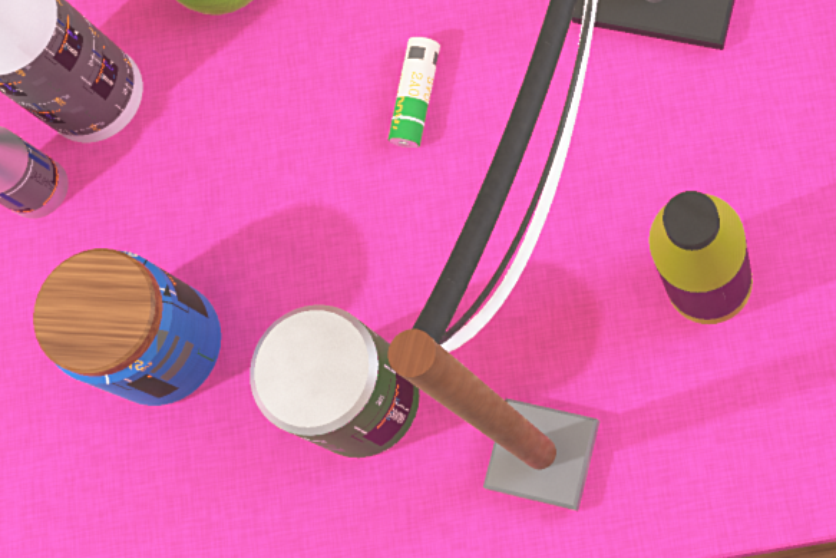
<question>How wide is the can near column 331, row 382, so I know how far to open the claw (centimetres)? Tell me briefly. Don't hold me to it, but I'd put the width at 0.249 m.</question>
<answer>I'd estimate 7.1 cm.</answer>
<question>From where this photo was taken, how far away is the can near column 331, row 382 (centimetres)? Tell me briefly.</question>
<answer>The depth is 91.9 cm.</answer>
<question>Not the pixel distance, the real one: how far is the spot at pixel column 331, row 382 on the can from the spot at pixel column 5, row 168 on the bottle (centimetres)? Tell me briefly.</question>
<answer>Roughly 27 cm.</answer>
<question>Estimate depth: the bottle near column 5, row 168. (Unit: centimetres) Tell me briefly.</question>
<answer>The bottle near column 5, row 168 sits about 102.1 cm away.</answer>
